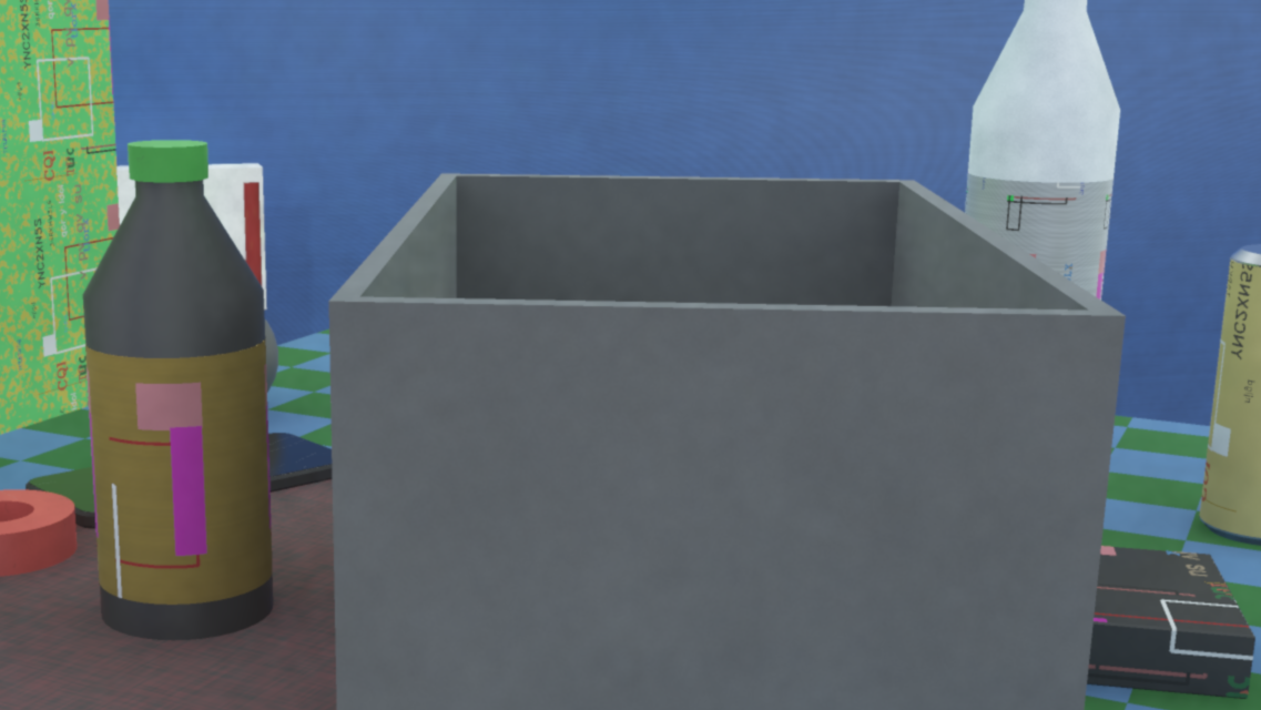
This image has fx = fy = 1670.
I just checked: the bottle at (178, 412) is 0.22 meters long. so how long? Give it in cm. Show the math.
Real size ≈ 22.0 cm (given)
Answer: 22.0 cm
